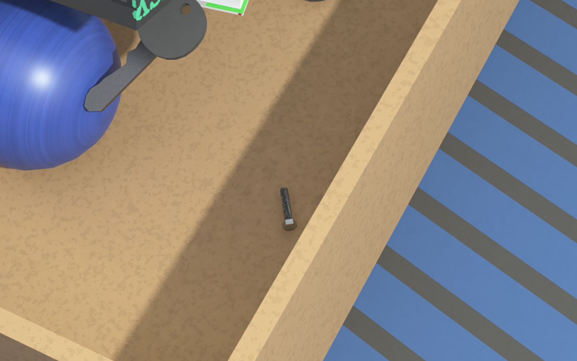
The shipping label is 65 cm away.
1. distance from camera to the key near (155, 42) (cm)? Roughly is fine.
approx. 48 cm
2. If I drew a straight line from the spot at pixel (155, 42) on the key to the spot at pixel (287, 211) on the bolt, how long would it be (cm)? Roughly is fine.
approx. 8 cm
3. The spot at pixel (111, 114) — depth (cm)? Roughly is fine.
approx. 50 cm
